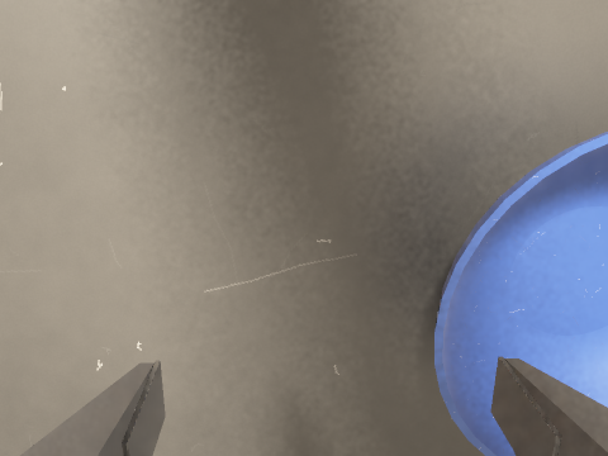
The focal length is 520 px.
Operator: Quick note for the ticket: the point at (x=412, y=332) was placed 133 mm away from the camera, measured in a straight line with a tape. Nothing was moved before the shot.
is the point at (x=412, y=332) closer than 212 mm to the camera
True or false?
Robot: true
